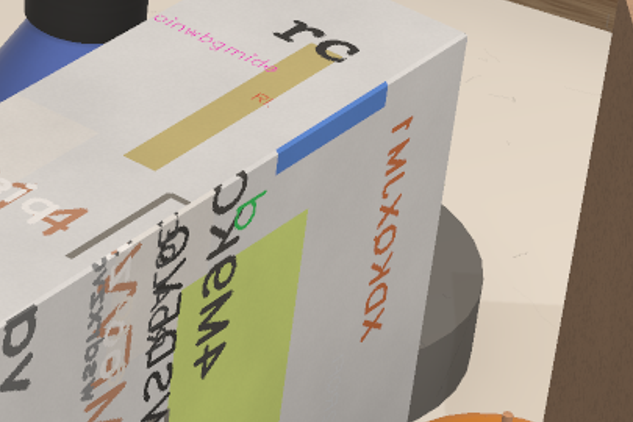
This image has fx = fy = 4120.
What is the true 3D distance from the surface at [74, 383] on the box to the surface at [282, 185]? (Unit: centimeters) 7.6cm
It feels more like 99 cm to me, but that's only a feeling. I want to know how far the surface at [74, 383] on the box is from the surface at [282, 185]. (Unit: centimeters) About 7.6cm.
